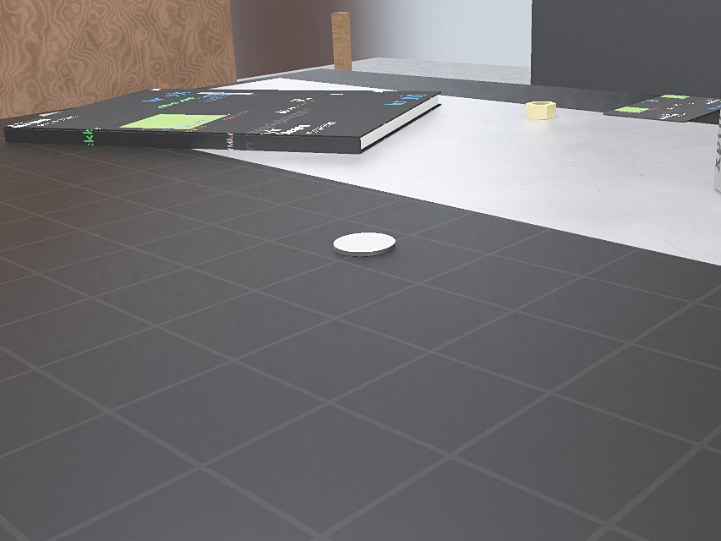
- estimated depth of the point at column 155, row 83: 89.9 centimeters.
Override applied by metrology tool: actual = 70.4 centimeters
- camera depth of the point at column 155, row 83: 70.4 centimeters.
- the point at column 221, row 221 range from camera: 28.8 centimeters.
